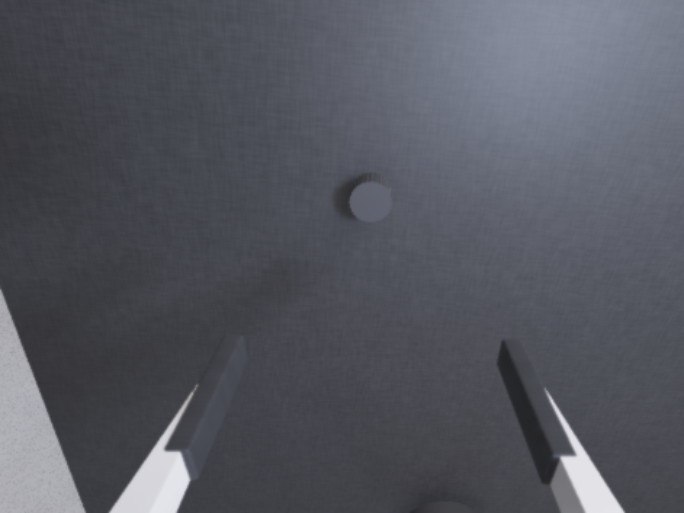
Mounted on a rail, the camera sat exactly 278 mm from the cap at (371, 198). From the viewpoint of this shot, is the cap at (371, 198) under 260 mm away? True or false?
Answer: false
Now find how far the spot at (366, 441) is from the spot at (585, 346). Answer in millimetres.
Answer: 258 mm
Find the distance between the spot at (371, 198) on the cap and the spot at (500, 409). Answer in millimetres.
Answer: I get 288 mm.
